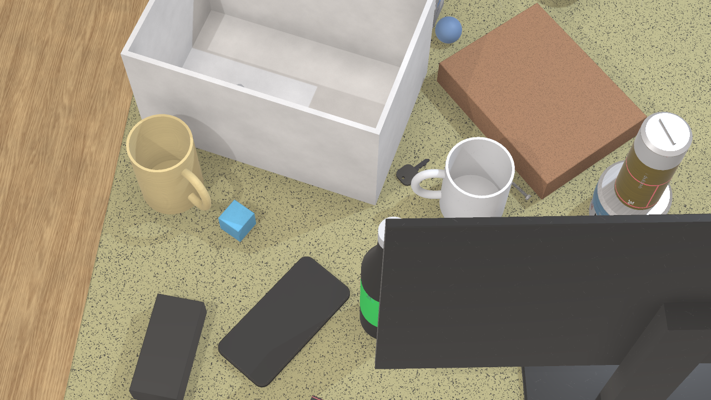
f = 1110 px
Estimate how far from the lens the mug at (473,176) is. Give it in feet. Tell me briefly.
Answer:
Depth: 4.4 feet.
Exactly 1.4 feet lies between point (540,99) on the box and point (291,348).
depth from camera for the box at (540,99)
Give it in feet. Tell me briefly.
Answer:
4.4 feet.
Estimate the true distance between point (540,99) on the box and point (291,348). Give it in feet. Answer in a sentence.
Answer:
No need to estimate: it's 1.4 feet.
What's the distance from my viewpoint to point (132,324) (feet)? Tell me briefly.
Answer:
Depth: 4.1 feet.
